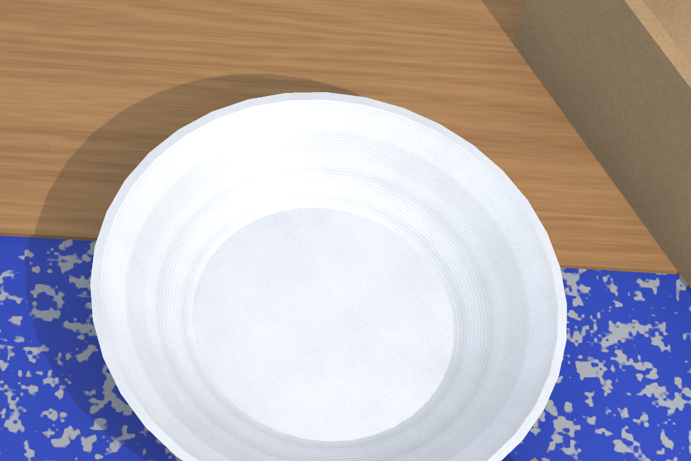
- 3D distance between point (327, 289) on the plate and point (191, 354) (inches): 2
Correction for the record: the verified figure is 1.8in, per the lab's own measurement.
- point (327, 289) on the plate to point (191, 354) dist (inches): 1.8
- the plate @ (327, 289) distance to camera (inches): 27.6
